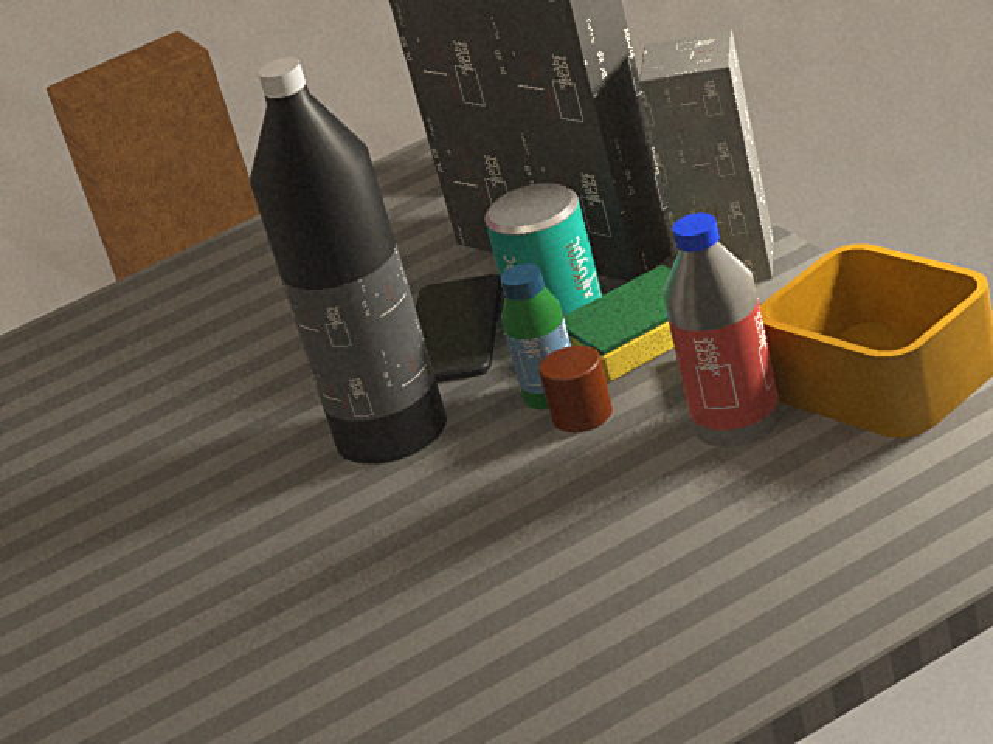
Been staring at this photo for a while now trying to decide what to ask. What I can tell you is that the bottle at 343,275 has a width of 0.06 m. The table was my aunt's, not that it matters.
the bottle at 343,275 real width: 0.06 m
